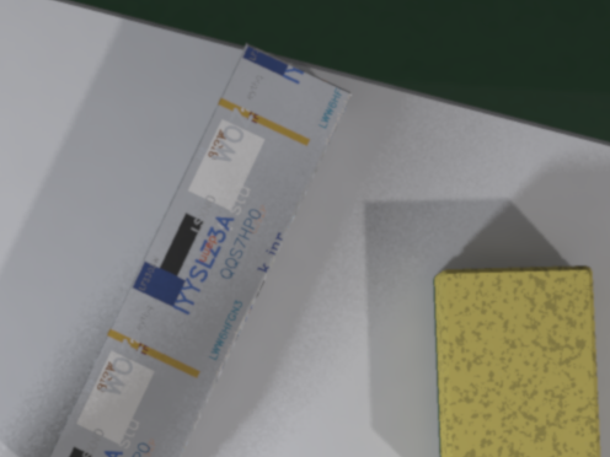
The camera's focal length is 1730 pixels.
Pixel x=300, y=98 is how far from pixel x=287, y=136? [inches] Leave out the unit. 0.6
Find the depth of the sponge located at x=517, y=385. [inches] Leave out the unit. 26.9
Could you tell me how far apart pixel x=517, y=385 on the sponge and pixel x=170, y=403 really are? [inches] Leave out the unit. 5.4
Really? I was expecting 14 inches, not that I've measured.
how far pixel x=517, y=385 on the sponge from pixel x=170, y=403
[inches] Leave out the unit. 5.4
